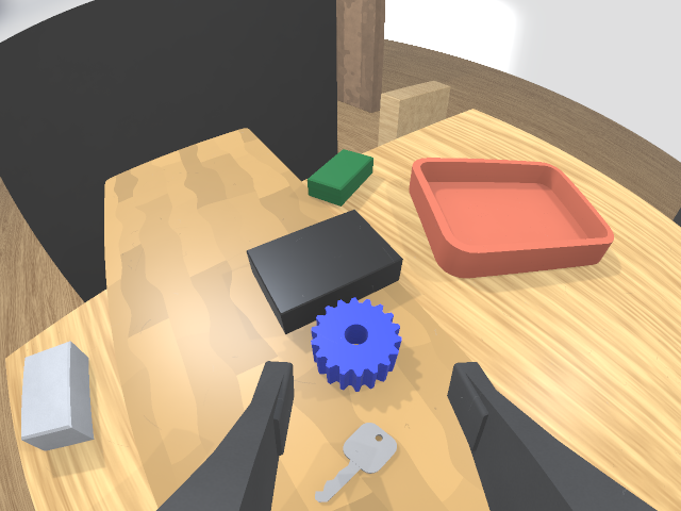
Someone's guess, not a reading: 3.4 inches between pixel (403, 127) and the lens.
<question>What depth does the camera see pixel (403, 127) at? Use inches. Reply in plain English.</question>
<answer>I'd estimate 70.3 inches.</answer>
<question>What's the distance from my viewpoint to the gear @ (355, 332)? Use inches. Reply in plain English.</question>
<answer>Estimated at 7.5 inches.</answer>
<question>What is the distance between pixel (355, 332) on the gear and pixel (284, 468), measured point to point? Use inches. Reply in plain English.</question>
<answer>Close to 3.4 inches.</answer>
